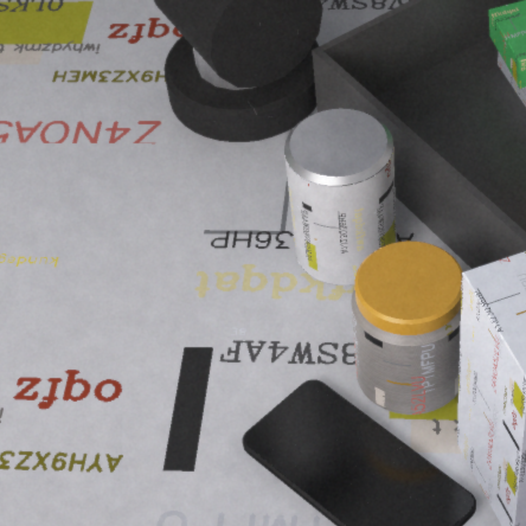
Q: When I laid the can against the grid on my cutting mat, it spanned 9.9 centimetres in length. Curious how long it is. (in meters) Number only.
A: 0.099
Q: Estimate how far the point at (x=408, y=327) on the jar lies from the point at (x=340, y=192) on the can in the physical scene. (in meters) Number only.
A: 0.096
